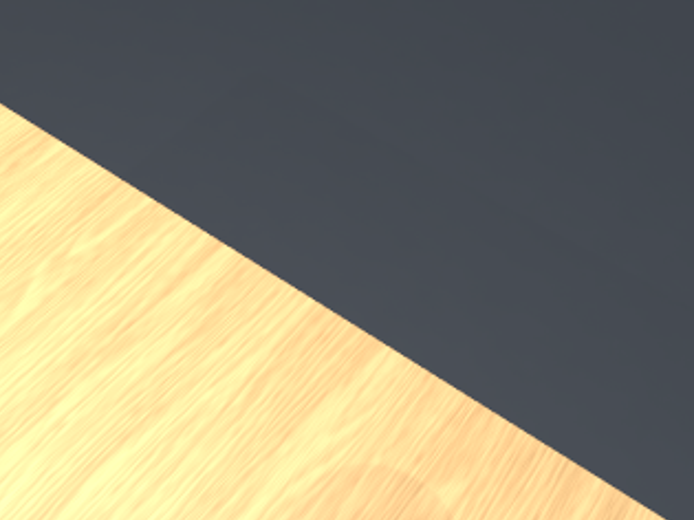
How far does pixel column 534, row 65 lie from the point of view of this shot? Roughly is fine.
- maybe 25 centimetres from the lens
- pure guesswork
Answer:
About 212 centimetres
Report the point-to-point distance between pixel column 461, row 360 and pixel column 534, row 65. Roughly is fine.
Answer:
About 88 centimetres
